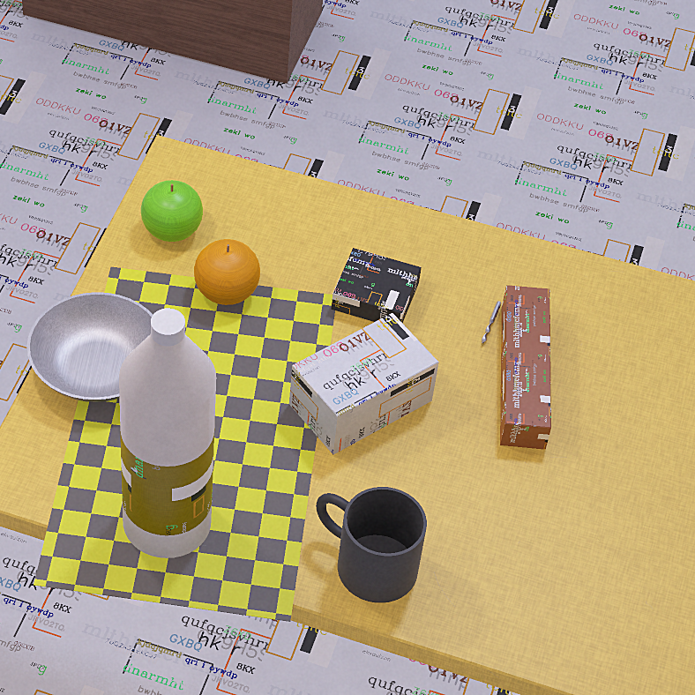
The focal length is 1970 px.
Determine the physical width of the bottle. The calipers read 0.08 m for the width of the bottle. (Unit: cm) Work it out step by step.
True size = 8.0 cm (your figure)
No estimate is needed, so the answer is 8.0 cm.
